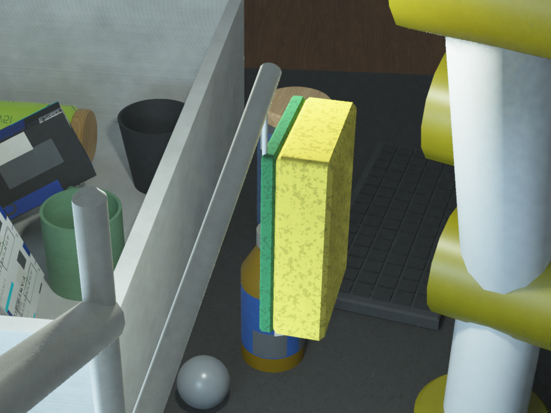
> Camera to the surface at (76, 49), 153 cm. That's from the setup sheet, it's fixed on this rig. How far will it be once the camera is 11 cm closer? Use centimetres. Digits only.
142
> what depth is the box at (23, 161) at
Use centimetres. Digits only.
127
